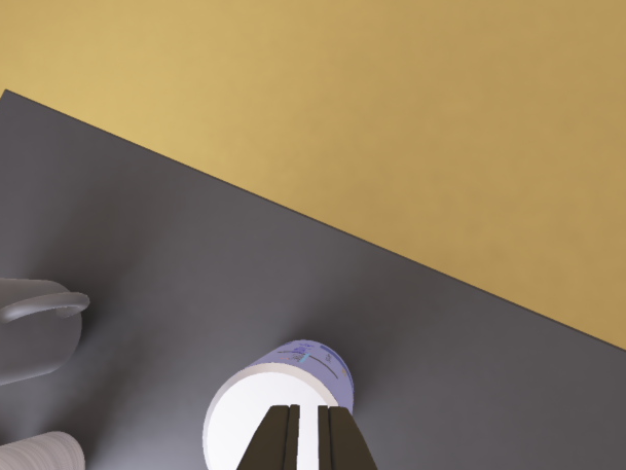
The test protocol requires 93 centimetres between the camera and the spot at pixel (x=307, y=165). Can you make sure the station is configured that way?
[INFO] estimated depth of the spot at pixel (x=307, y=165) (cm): 106.9
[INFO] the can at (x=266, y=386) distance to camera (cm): 19.8
